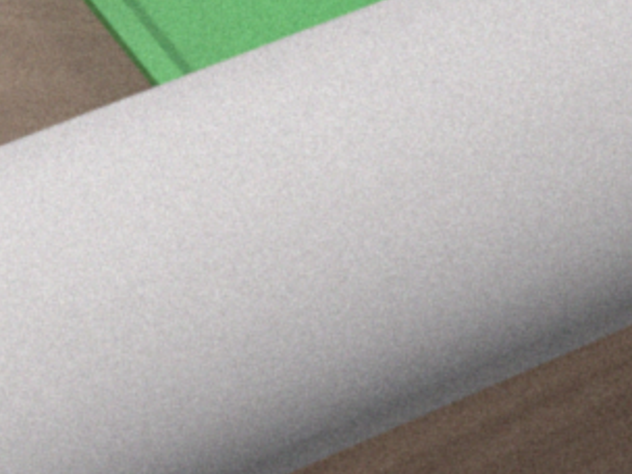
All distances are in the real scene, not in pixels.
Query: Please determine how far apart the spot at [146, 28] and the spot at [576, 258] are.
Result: 399 mm
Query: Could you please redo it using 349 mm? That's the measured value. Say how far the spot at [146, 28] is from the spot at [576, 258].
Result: 349 mm
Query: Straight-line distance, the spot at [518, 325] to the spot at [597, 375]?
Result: 343 mm
